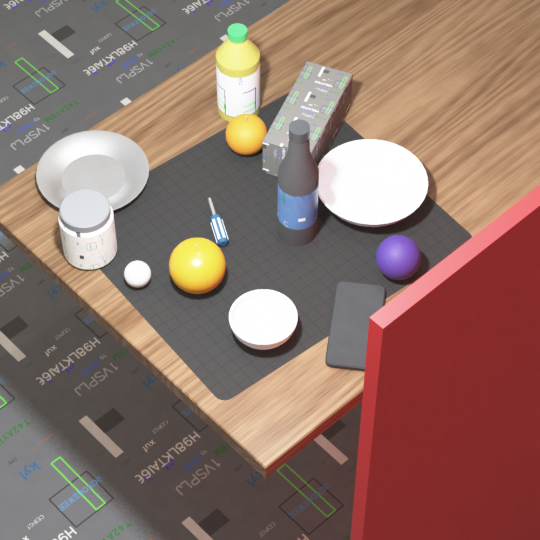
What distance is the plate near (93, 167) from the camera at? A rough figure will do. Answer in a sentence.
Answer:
The range from the camera to the plate near (93, 167) is 247 cm.
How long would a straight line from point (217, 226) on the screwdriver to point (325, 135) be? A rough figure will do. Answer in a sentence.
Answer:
Between point (217, 226) on the screwdriver and point (325, 135), the distance is 23 cm.
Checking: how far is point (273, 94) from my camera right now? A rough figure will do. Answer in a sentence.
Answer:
The z-distance from the camera to point (273, 94) is 258 cm.
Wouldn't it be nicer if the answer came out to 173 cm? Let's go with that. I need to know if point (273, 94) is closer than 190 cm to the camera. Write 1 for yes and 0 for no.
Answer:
0
